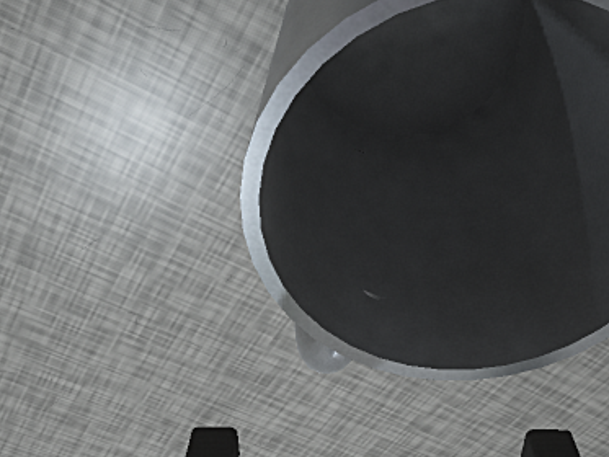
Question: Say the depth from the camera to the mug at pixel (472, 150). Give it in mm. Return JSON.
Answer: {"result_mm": 181}

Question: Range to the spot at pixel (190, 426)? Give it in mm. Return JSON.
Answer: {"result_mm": 302}

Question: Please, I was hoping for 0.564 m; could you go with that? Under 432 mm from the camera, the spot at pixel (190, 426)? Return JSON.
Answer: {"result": true}

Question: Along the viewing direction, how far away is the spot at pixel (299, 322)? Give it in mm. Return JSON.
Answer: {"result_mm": 112}

